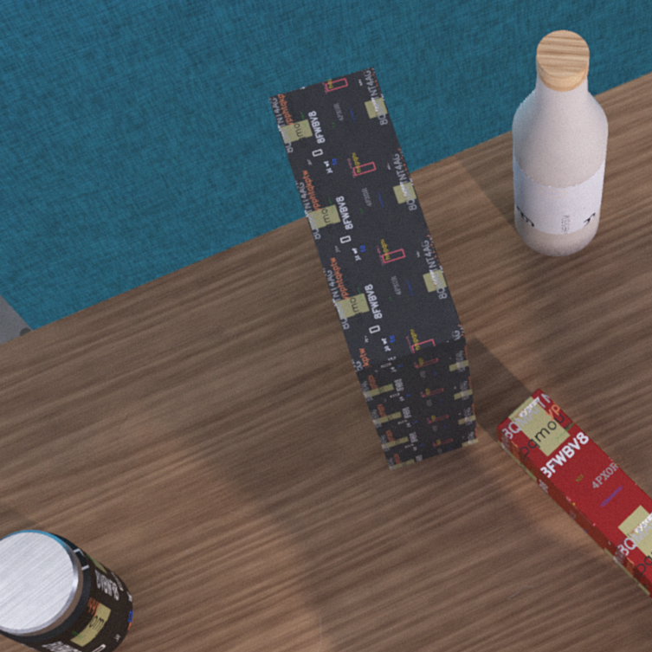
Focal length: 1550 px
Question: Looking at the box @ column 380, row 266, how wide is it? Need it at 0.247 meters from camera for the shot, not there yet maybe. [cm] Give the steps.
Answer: Depth ~ 85.5 cm
Edges: (328, 284), (435, 250)
Apparent span = sqrt((435 - 328)**2 + (284 - 250)**2) = 112 px
Real span = depth * apparent span / focal length = 85.5 * 112 / 1550 = 6.2 cm
